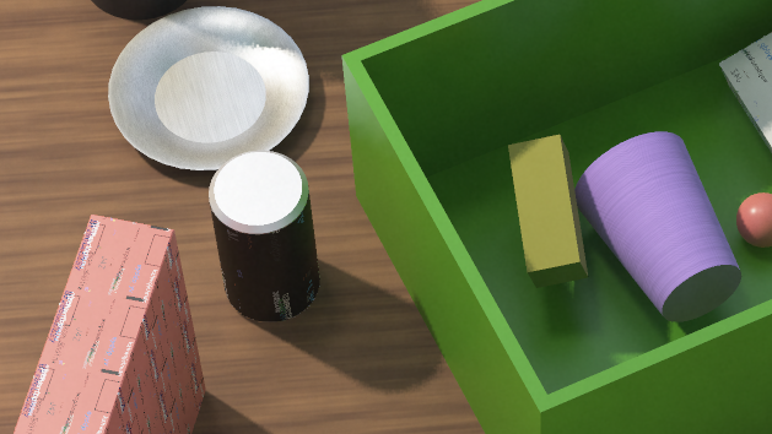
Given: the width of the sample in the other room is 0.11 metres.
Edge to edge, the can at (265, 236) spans 0.06 metres.
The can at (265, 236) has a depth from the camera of 2.05 metres.
